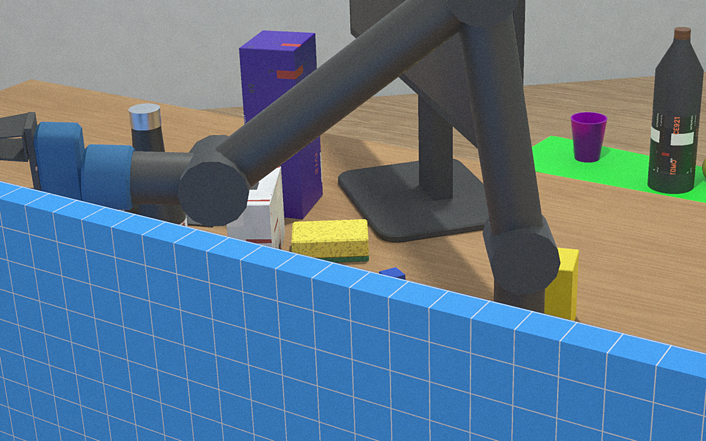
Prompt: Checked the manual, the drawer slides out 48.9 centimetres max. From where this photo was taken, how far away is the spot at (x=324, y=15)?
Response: The depth of the spot at (x=324, y=15) is 419.7 centimetres.

